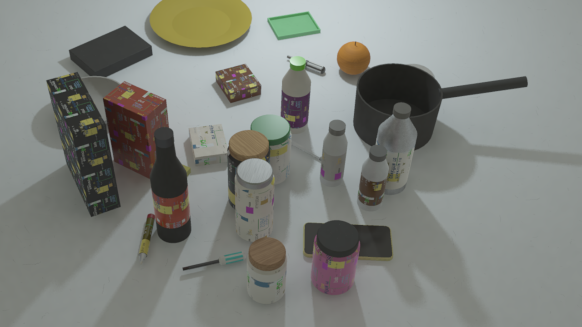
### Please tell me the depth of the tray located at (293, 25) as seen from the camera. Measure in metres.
1.75 m

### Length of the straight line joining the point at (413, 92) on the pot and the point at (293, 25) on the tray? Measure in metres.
0.37 m

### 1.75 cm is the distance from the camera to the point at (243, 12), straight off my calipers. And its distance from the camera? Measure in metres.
Roughly 1.75 m. The 1.75 cm figure must have the wrong number or unit.

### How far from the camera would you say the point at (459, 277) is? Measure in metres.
1.24 m

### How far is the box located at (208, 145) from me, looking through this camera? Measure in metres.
1.41 m

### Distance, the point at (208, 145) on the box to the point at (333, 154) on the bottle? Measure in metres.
0.25 m

